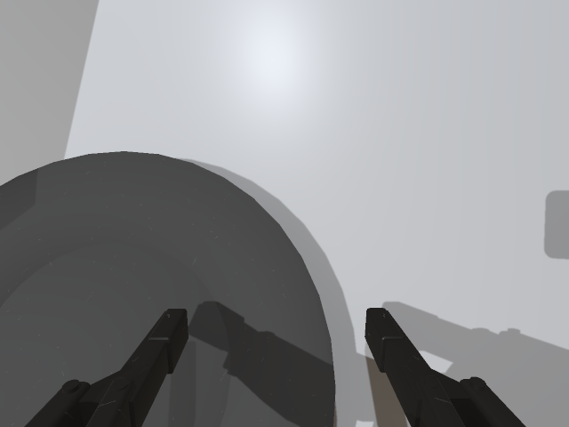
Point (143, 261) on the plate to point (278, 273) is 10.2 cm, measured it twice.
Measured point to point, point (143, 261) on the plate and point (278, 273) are 10.2 cm apart.
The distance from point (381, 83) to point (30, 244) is 30.7 cm.
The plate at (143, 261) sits 24.1 cm from the camera.
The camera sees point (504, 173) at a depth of 25.5 cm.
